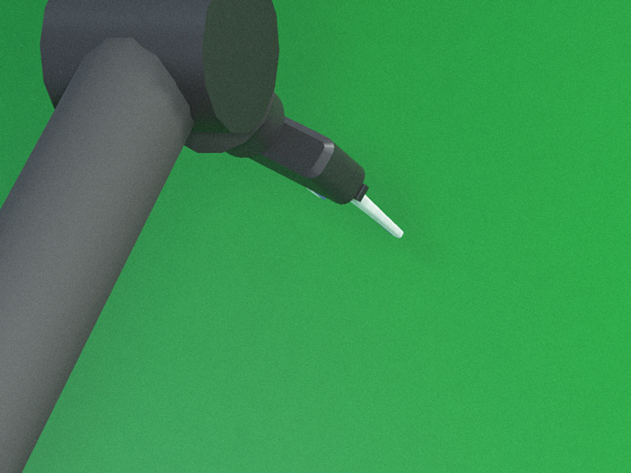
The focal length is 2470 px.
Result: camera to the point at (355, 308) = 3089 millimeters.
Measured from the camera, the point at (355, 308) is 3089 millimeters away.
